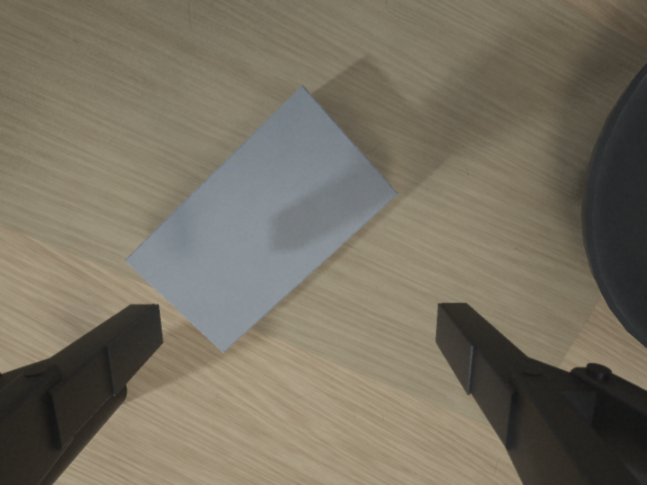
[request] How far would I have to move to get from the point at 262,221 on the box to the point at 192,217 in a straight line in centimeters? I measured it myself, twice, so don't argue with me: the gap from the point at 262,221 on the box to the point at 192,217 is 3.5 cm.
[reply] 3.5 cm
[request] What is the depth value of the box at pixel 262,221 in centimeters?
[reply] approx. 18.2 cm
